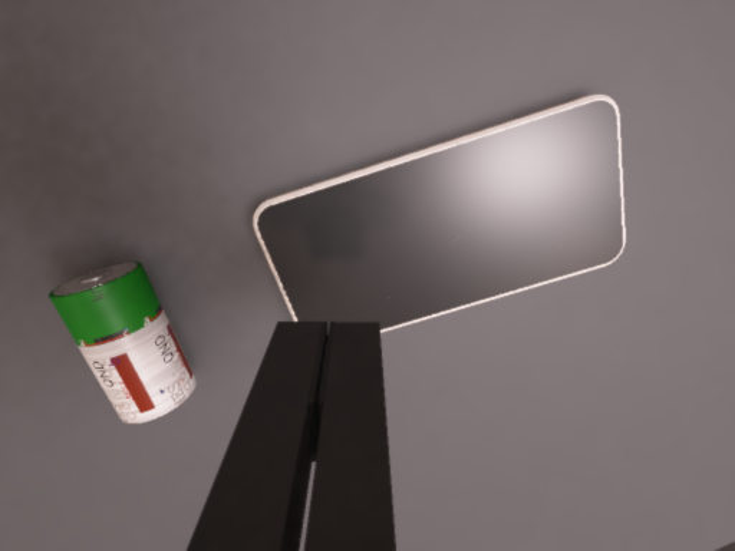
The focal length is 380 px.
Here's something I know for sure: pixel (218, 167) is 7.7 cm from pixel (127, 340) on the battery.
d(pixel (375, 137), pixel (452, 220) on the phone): 4.7 cm
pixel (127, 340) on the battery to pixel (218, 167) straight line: 7.7 cm
